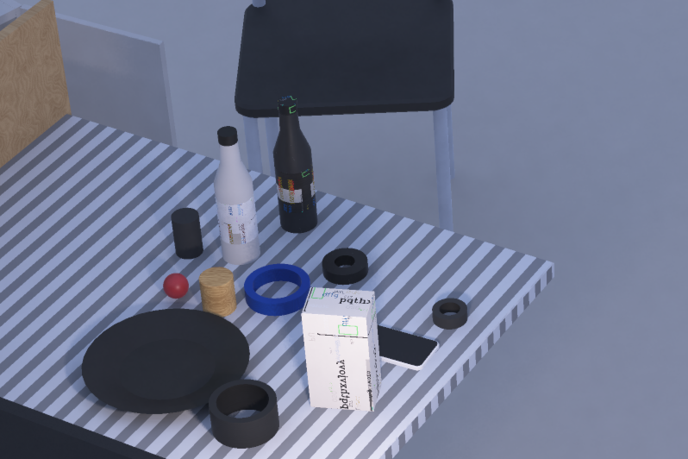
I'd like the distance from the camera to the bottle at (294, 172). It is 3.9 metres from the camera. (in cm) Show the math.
Depth = 390.0 cm (given)
There's nothing to calculate: the depth is 390.0 cm.
